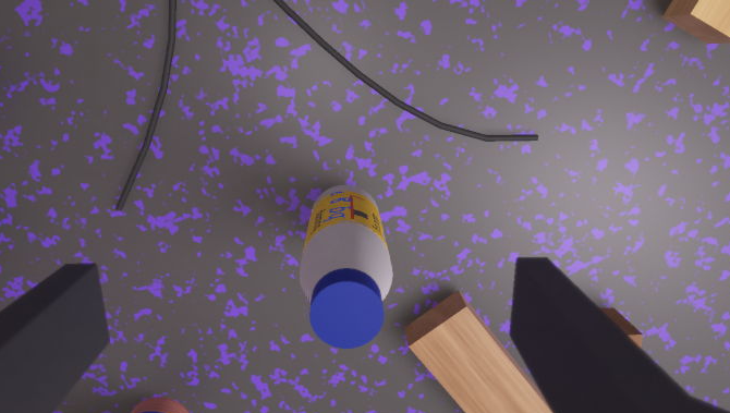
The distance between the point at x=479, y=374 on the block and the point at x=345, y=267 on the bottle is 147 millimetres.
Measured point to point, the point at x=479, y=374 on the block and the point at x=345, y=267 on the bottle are 147 millimetres apart.
